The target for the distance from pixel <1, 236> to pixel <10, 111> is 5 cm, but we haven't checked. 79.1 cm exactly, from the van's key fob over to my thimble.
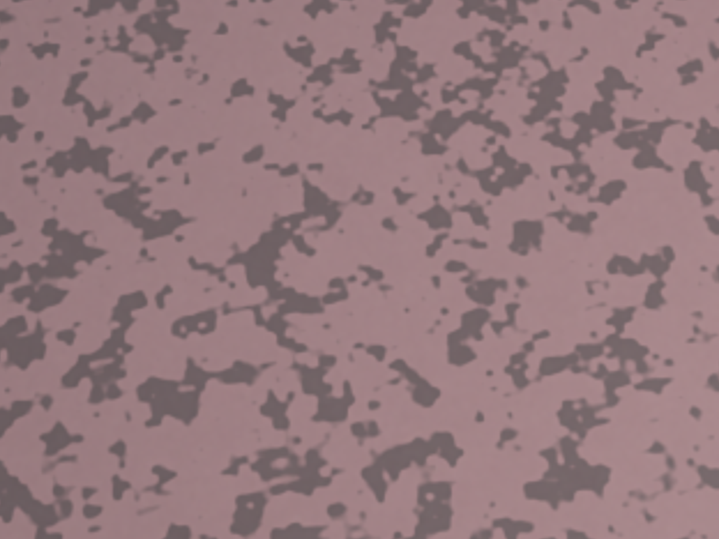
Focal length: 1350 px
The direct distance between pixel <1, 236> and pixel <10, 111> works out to 2.8 cm.
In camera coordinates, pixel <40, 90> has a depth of 27.3 cm.
